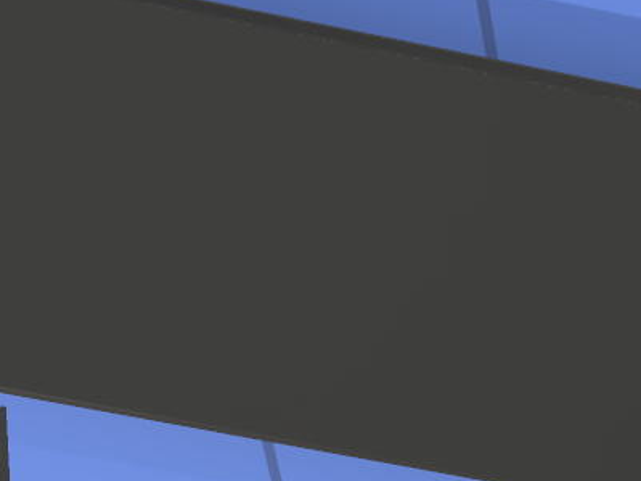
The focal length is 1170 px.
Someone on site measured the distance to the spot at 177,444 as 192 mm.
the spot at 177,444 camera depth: 192 mm.
